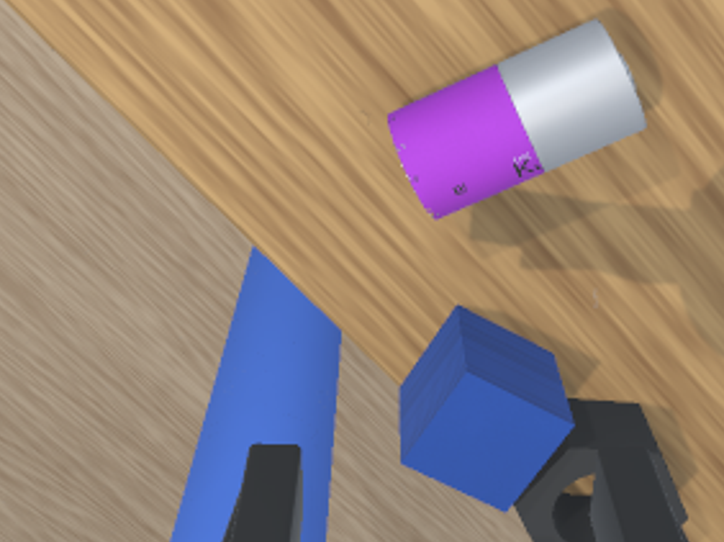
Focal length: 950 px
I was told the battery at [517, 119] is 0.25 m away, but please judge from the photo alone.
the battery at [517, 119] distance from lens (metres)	0.19
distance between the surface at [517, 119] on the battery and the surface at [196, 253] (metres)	0.95
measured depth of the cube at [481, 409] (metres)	0.22
